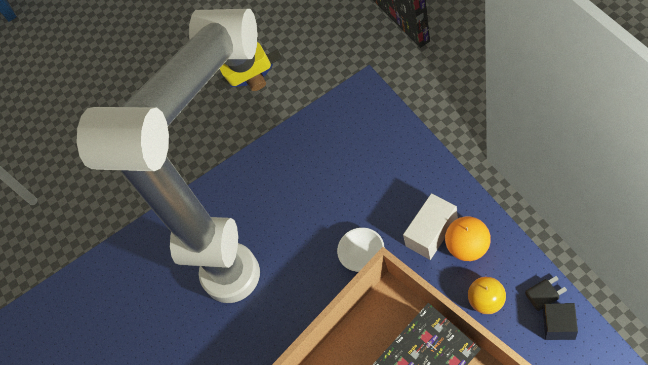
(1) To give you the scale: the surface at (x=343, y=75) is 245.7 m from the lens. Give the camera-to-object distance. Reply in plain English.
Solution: It looks closer to 245.7 centimetres, so I'd double-check that 245.7 m.
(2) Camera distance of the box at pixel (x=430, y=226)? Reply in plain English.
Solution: Approximately 130 centimetres.
